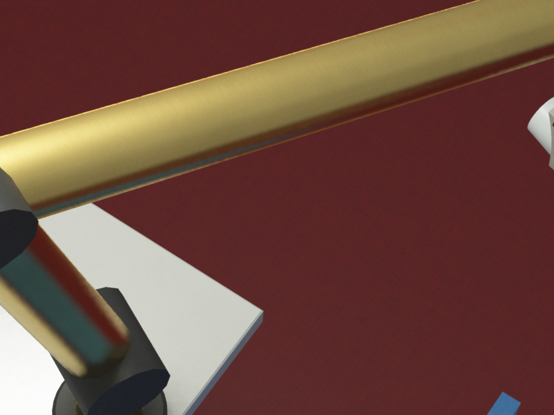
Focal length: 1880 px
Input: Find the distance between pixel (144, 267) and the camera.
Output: 1.95 m
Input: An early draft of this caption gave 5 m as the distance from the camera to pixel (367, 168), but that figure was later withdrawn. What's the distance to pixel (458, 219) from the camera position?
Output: 2.93 m
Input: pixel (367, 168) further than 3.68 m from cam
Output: no
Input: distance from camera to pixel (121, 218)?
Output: 2.9 m
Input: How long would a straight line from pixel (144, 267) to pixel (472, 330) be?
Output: 0.99 m
